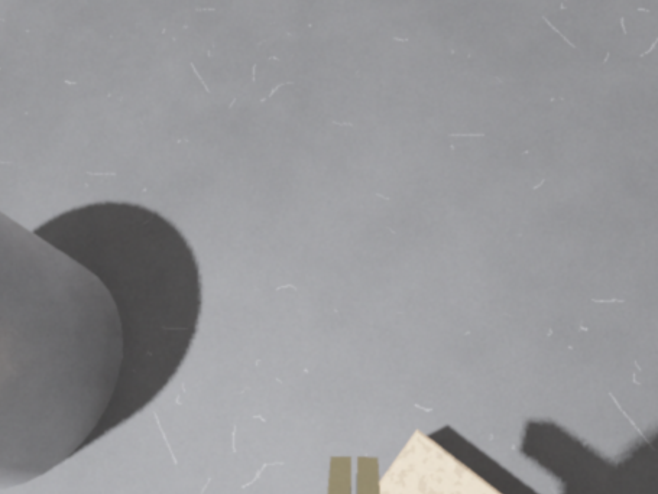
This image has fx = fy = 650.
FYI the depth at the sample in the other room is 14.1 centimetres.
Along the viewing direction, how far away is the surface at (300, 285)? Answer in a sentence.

I'd estimate 24.7 centimetres.

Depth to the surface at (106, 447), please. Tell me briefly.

Roughly 23.9 centimetres from the viewpoint.

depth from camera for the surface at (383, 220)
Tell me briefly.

Somewhere near 25.1 centimetres.

